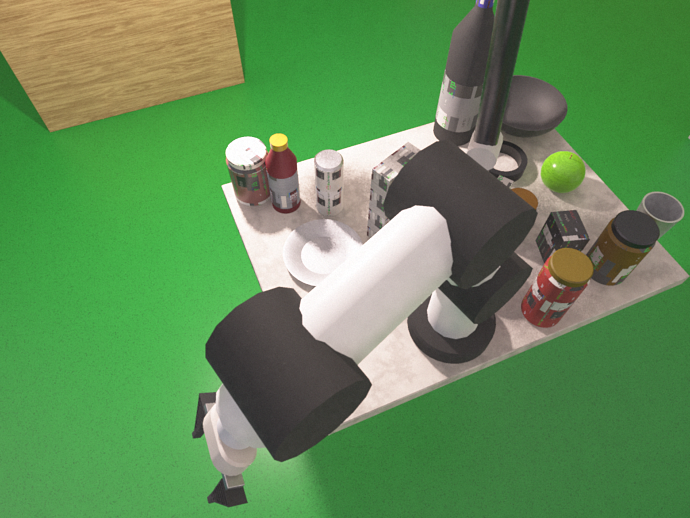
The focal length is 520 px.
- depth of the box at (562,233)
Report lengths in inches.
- 35.1 inches
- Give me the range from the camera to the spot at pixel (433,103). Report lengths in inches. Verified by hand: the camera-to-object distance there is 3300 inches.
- About 92.1 inches, going by the photo. Is 3300 inches a typo?
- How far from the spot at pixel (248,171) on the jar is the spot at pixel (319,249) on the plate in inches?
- 7.5 inches
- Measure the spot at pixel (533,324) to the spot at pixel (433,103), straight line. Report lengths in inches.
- 65.4 inches
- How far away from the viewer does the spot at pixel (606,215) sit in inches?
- 40.4 inches
